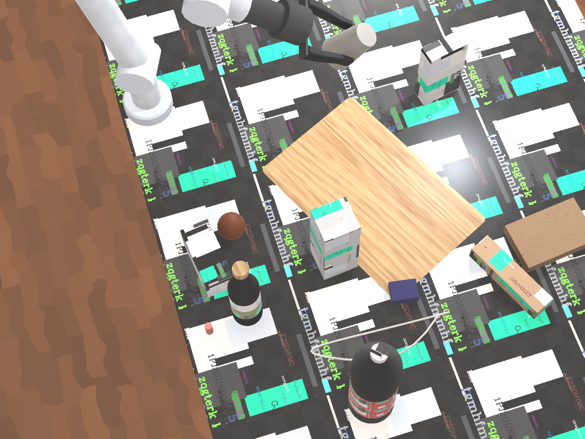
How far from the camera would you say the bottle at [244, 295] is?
approx. 2.03 metres
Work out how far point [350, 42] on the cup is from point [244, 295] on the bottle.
approx. 0.5 metres
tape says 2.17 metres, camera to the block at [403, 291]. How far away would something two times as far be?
4.34 metres
